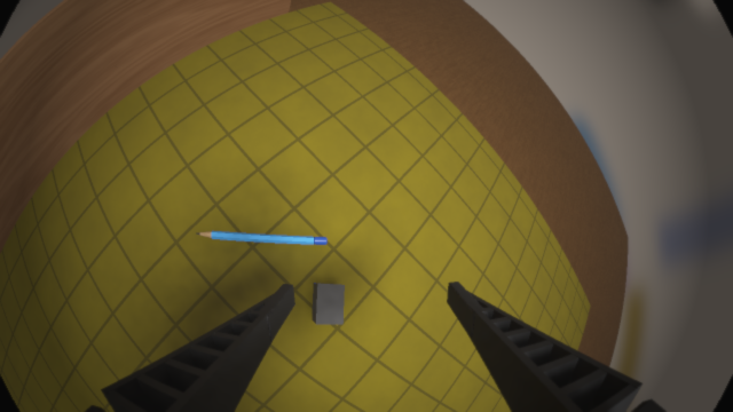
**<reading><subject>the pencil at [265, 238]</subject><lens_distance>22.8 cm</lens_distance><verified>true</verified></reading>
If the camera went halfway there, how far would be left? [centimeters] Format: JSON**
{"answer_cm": 11.4}

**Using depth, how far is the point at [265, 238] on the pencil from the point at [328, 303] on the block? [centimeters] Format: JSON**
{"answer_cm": 8.6}

